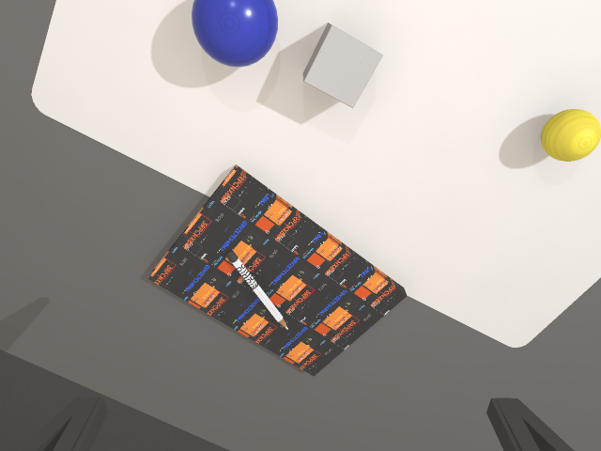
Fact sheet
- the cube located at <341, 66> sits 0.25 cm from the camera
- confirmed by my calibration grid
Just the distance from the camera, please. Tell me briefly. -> I think there's been a mix-up: it looks like 28.3 cm, not 0.25 cm.
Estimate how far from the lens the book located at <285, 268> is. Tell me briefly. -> Around 39 cm.
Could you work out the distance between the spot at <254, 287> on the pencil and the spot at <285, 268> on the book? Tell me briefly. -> My estimate is 3.3 cm.
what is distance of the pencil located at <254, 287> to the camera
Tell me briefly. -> About 39.1 cm.
